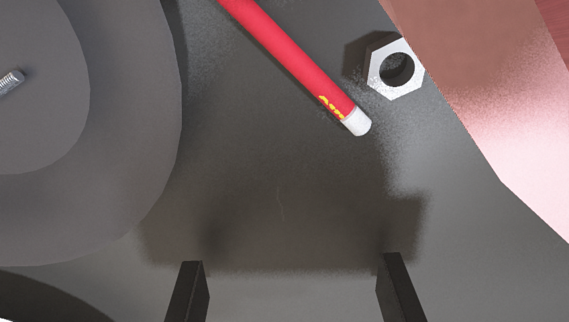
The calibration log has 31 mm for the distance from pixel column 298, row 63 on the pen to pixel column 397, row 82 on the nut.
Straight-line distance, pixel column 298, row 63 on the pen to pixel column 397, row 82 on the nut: 31 mm.
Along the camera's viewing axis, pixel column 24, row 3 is 102 mm out.
